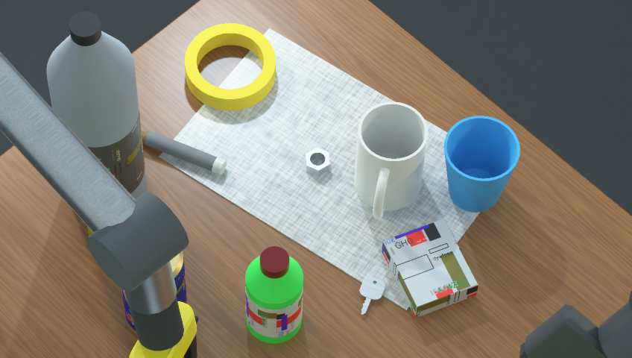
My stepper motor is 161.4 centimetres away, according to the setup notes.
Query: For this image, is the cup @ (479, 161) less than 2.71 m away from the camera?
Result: Yes.
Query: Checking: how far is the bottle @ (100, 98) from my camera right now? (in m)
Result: It's roughly 1.98 m from the lens.
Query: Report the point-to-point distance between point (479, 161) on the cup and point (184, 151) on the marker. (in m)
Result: Approximately 0.32 m.
